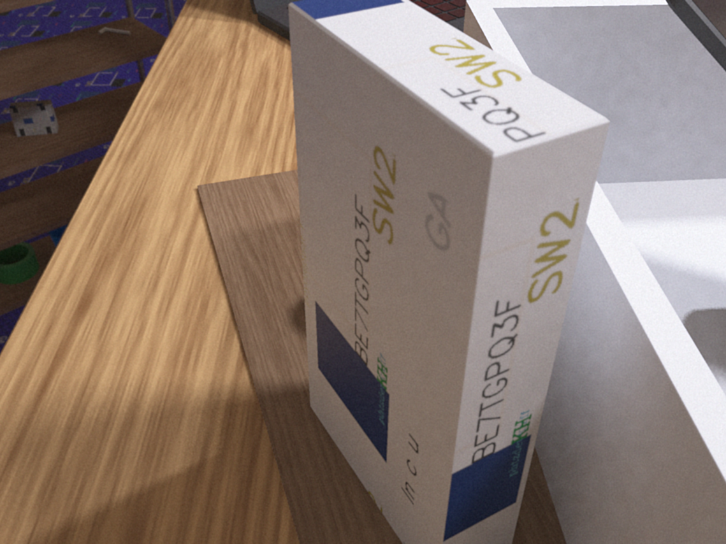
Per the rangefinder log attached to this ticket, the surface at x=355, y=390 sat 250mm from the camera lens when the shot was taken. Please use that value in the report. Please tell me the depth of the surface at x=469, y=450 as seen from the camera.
201mm
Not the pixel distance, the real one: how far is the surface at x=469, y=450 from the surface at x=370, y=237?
61mm
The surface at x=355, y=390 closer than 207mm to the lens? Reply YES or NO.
NO
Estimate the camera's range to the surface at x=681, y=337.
186mm
